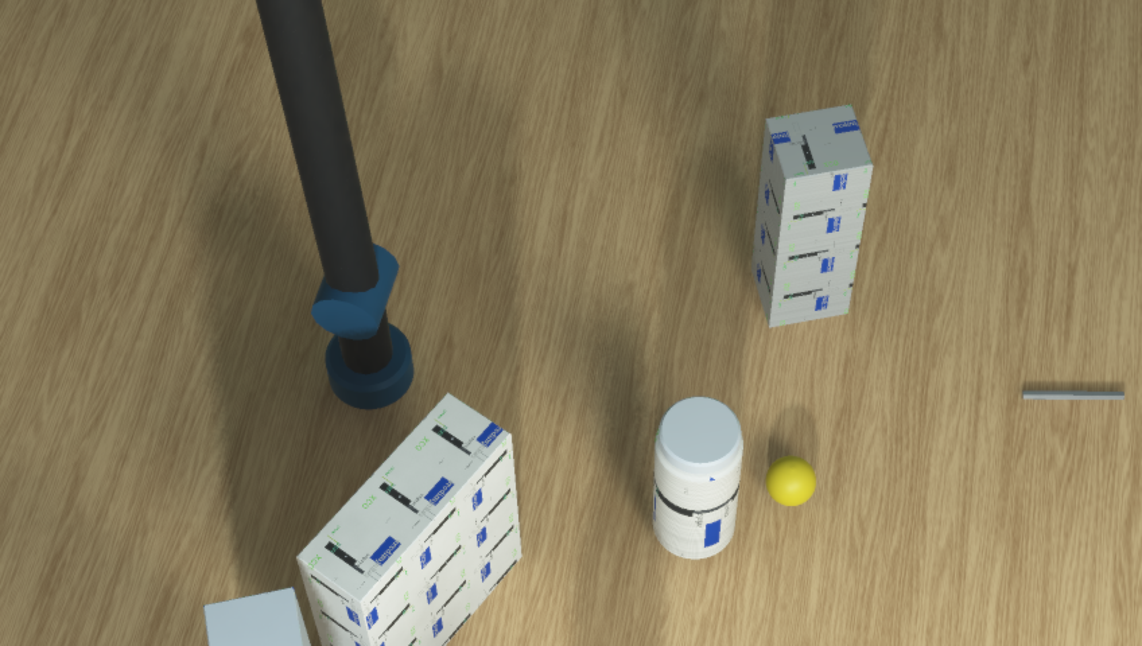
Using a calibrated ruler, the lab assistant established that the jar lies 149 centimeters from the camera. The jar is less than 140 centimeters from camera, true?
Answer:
no
